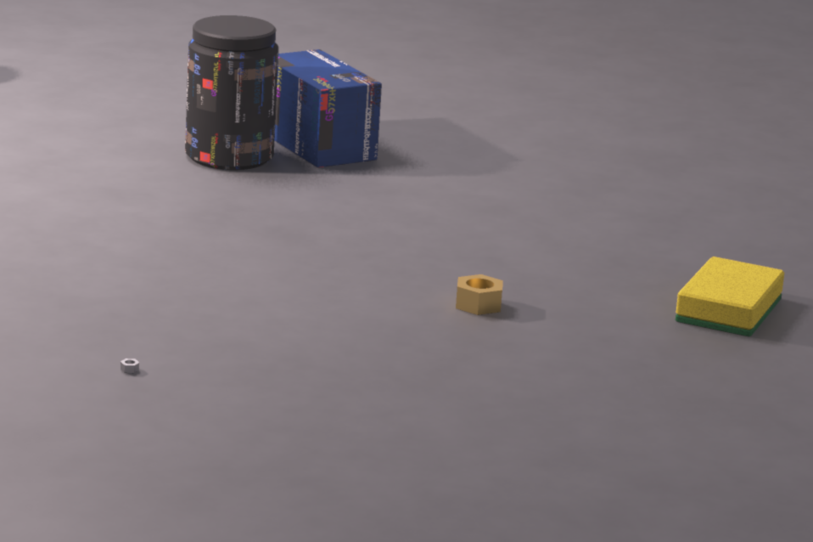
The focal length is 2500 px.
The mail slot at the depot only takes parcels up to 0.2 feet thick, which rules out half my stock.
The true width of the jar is 0.3 feet.
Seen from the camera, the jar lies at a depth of 7.9 feet.
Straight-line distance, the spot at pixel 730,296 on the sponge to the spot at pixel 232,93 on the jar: 1.8 feet.
